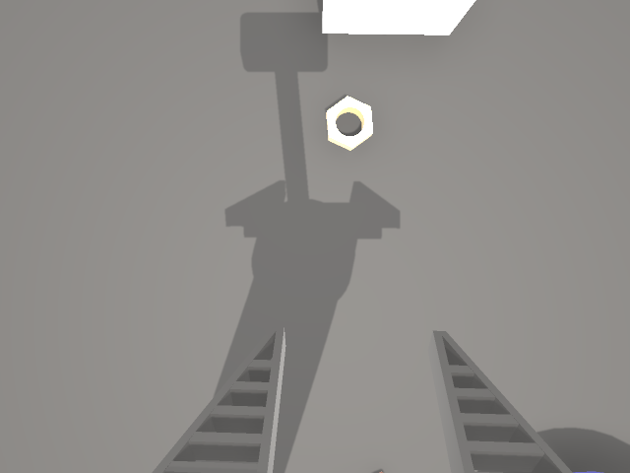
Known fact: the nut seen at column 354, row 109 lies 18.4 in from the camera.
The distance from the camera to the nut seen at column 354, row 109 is 18.4 in.
